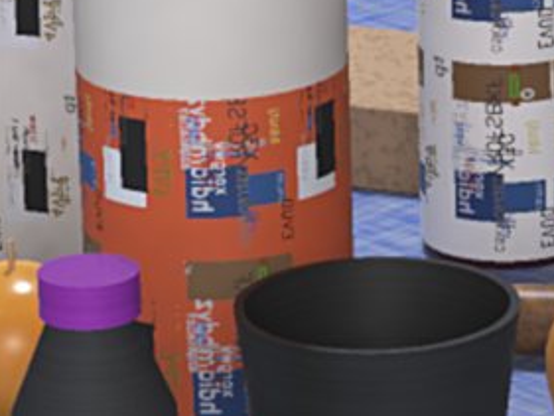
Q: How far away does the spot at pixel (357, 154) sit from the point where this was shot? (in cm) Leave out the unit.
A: 194
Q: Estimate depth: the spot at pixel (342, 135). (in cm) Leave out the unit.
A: 157
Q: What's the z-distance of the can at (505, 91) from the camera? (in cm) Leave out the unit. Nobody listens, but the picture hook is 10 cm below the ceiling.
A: 182
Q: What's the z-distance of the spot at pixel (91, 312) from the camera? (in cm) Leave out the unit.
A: 142
